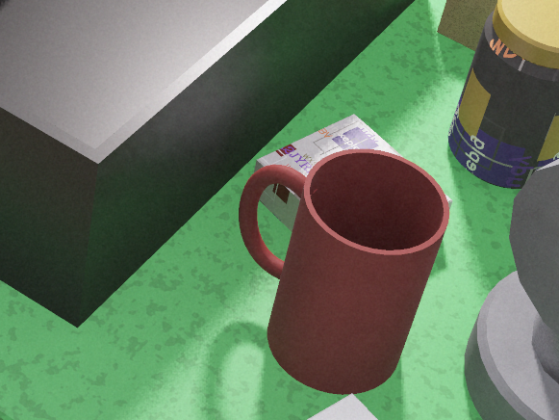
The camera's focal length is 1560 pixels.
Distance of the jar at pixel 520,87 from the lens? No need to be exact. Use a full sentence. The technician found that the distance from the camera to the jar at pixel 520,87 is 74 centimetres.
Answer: The camera is separated from the jar at pixel 520,87 by 74 centimetres.
